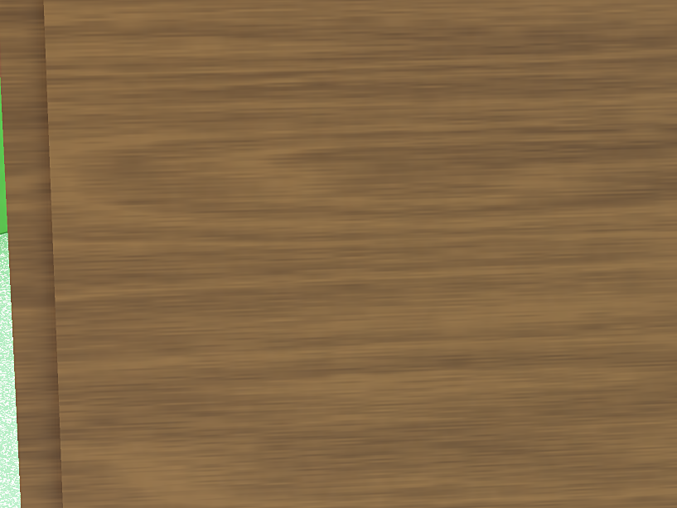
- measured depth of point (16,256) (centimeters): 36
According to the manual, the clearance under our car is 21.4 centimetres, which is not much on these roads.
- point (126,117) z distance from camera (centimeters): 34.8
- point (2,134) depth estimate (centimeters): 290.1
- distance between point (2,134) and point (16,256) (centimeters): 258
